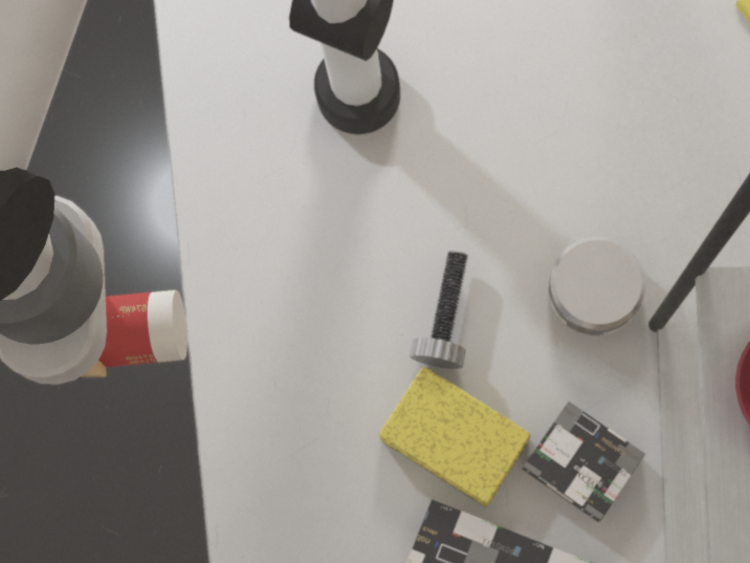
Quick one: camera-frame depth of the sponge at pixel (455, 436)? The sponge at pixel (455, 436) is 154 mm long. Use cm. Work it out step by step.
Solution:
Actual size = 15.4 cm (as stated)
Opposite edges: (399, 401), (509, 471)
Size in pixels = √((509 − 399)² + (471 − 401)²) = 130 px
Focal length ≈ 1290 px
Depth = focal length × actual size / size in pixels = 1290 × 15.4 / 130 = 152.8 cm
